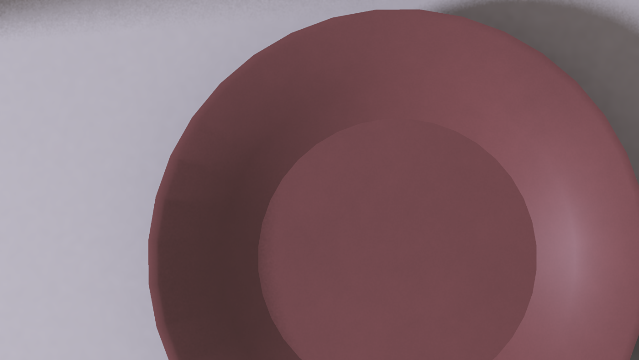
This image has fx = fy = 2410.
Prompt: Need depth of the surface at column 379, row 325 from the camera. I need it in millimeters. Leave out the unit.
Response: 895

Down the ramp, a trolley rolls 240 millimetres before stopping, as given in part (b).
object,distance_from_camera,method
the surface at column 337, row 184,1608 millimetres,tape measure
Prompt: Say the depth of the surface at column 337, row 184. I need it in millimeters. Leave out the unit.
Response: 1608

